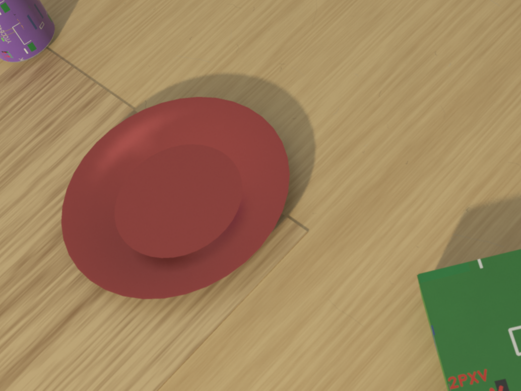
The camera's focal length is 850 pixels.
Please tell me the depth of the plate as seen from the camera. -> 70.3 cm
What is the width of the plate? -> 19.5 cm
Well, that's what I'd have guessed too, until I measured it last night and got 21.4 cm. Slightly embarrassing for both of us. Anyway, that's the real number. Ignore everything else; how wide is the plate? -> 21.4 cm
